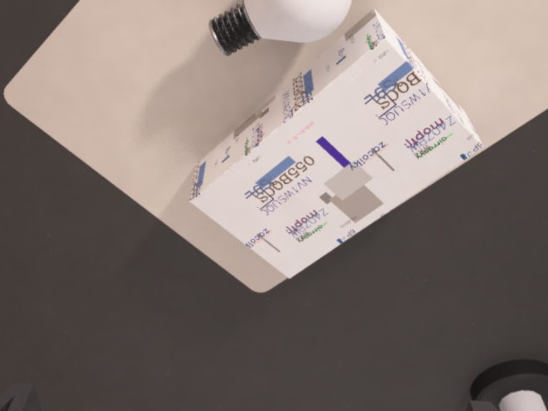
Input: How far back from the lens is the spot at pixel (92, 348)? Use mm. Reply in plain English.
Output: Along the camera's viewing axis, the spot at pixel (92, 348) is 604 millimeters out.
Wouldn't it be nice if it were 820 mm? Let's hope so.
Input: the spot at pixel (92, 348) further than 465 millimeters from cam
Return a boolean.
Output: True
